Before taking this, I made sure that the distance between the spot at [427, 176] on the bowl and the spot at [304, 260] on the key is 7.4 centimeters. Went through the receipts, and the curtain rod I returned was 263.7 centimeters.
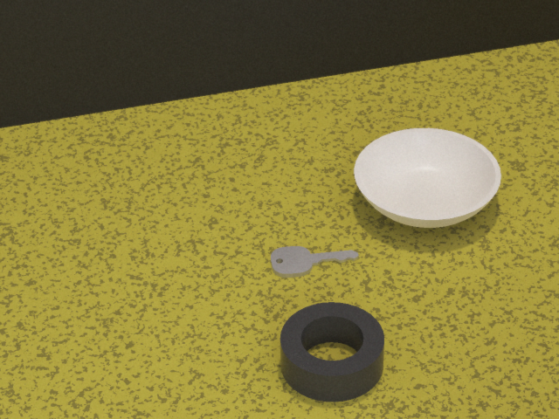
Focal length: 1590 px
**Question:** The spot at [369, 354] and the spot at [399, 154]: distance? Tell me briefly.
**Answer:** It comes to 12.6 centimeters.

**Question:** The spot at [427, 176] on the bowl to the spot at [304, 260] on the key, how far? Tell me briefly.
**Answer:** Straight line: 7.4 centimeters.

